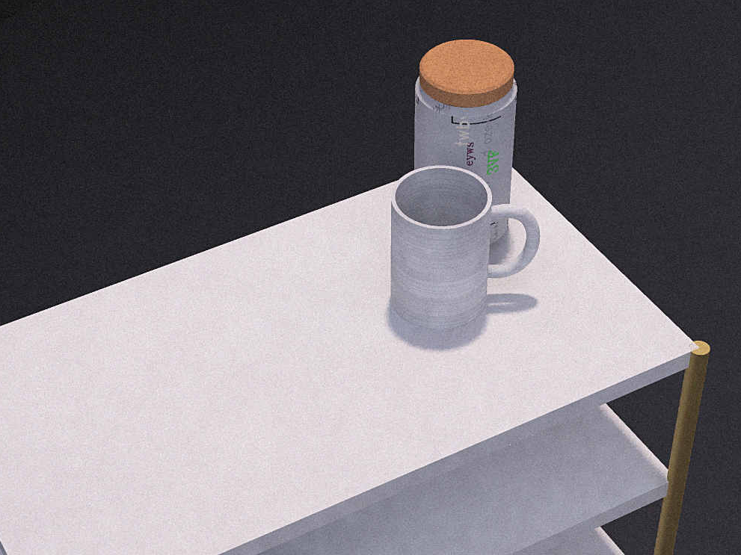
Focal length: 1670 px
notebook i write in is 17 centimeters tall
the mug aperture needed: 11 centimeters
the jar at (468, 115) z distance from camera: 119 centimeters
